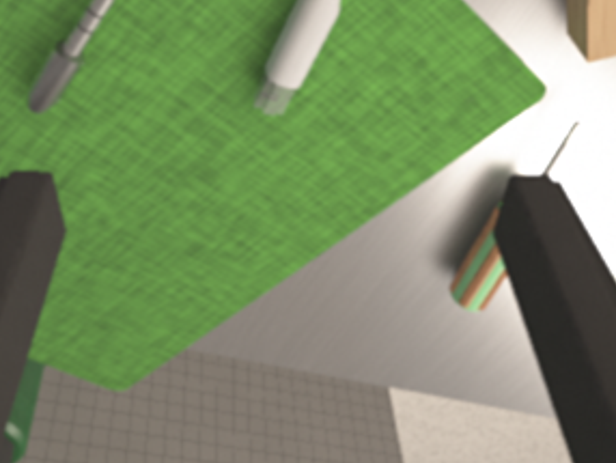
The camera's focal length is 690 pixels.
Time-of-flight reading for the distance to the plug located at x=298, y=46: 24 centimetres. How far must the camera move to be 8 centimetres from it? Going by the figure you gave, it's 16 centimetres.
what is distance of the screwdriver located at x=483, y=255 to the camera Along the camera's viewing axis, the screwdriver located at x=483, y=255 is 34 centimetres out.
